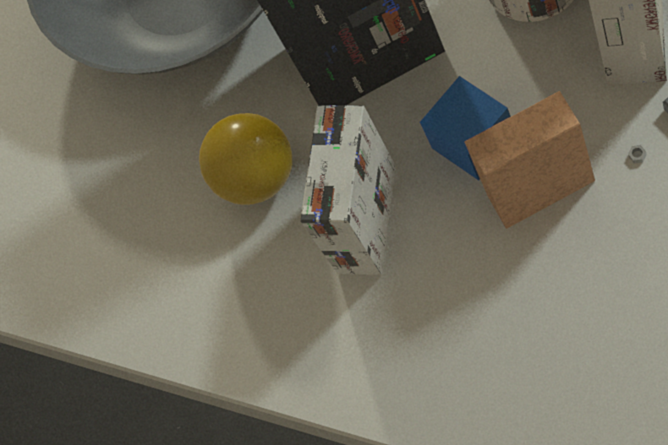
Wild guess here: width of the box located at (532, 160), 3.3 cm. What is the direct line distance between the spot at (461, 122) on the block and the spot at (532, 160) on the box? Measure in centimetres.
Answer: Estimated: 7.1 cm.
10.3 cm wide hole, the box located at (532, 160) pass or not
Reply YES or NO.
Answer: YES
